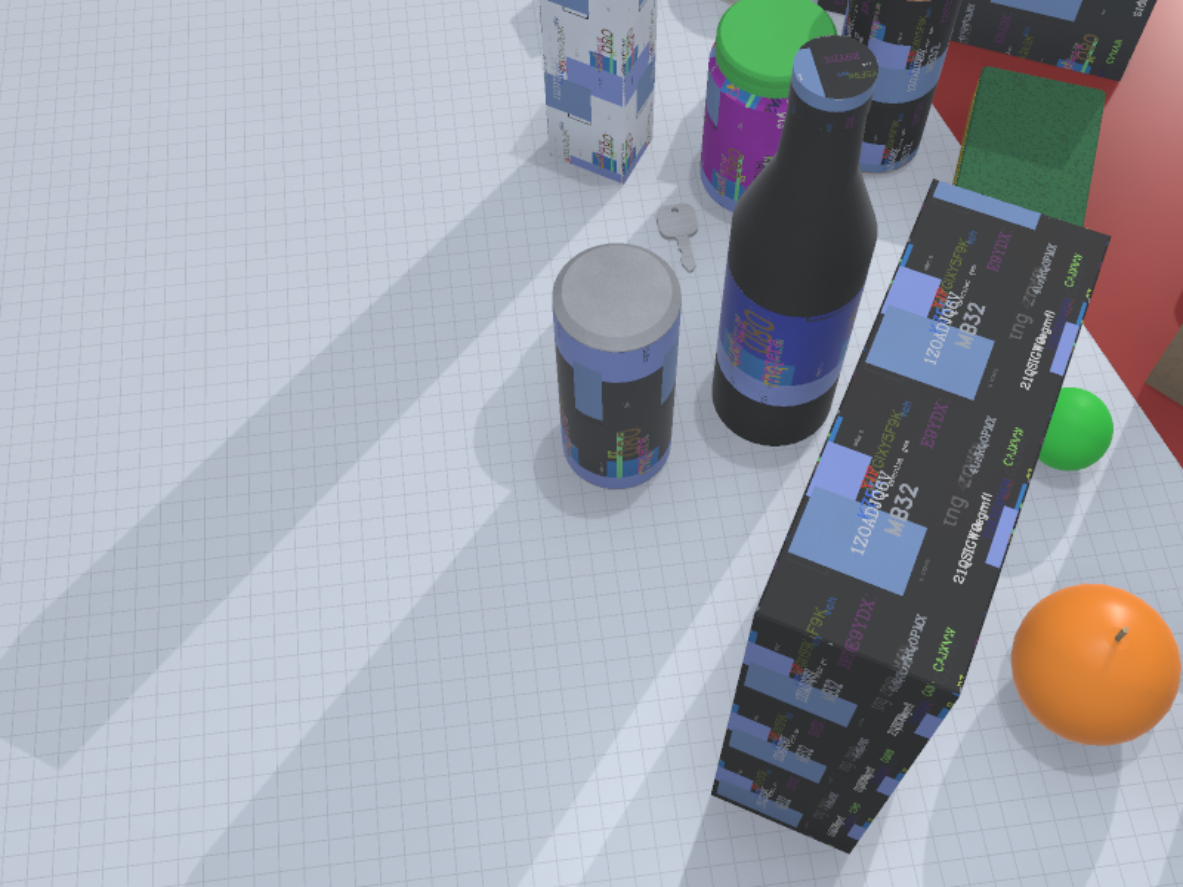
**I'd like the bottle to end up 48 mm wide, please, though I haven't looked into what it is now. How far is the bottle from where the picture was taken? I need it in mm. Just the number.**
554

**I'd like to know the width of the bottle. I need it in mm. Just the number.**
58

